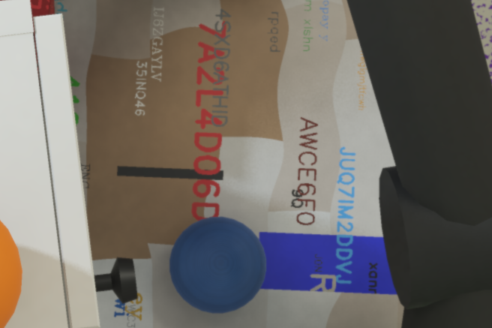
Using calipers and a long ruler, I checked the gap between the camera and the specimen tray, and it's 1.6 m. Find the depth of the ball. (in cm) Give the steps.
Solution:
True size ≈ 6.5 cm
Edges: (169, 264), (265, 264)
Size in pixels = 265 - 169 = 96 px
Focal length ≈ 2100 px
Depth = focal length * true size / size in pixels = 2100 * 6.5 / 96 = 142.2 cm
